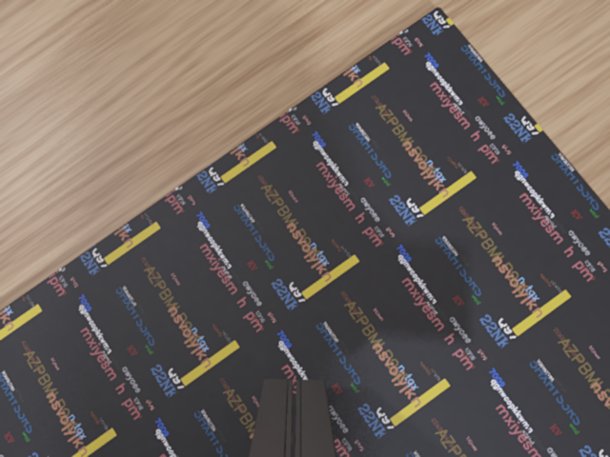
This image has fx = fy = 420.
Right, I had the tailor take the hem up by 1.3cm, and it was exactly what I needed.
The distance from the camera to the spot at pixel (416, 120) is 15.3cm.
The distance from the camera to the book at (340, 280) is 14.7cm.
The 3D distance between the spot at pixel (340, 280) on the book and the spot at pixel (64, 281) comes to 9.9cm.
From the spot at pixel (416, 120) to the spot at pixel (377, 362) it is 8.7cm.
